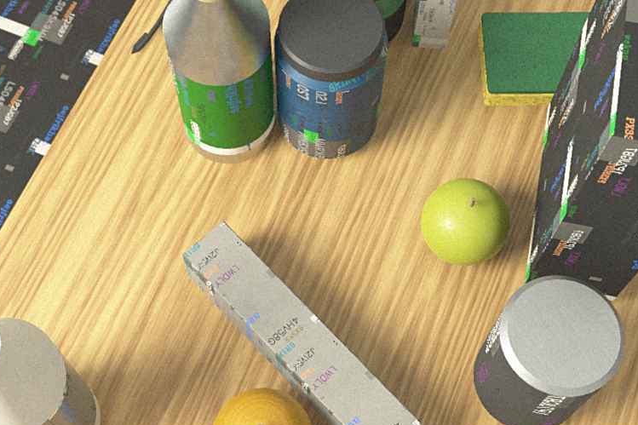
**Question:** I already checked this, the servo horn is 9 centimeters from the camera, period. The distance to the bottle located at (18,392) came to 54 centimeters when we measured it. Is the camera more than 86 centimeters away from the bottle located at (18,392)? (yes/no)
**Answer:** no

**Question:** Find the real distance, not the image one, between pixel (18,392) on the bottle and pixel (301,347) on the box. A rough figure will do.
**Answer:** approx. 19 centimeters

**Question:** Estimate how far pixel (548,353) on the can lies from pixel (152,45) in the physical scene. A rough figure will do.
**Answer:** approx. 40 centimeters

